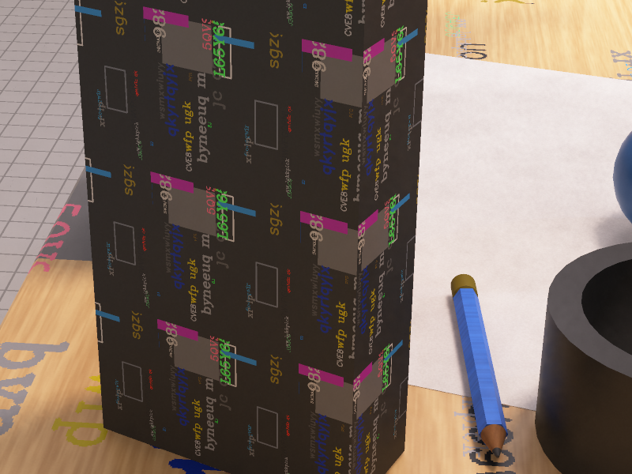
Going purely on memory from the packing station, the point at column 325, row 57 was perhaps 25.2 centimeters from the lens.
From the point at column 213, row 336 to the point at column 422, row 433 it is 8.7 centimeters.
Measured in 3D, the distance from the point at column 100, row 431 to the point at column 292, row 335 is 9.4 centimeters.
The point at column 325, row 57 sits 37.2 centimeters from the camera.
